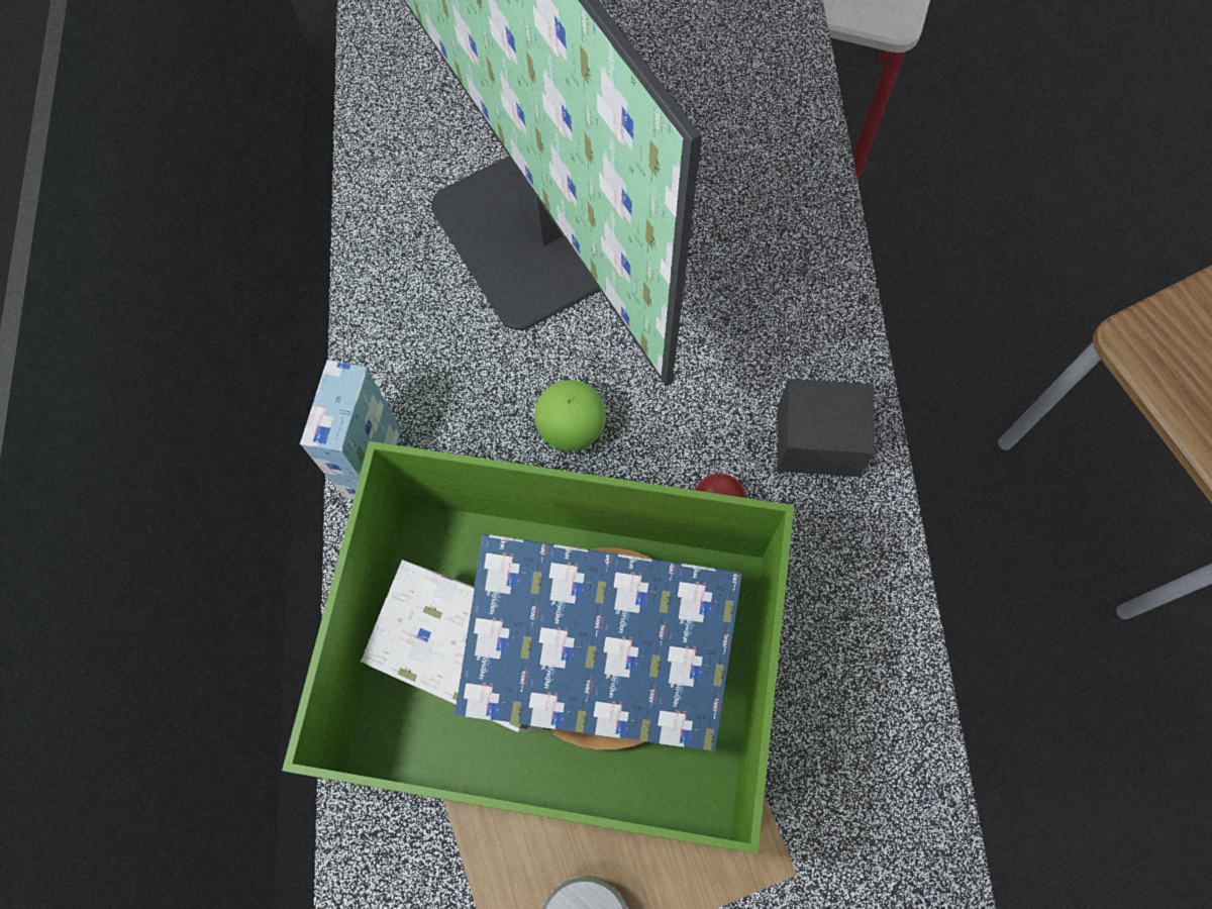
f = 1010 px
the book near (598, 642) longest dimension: 232 millimeters
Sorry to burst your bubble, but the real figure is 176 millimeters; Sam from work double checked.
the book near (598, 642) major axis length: 176 millimeters
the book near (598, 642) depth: 680 millimeters
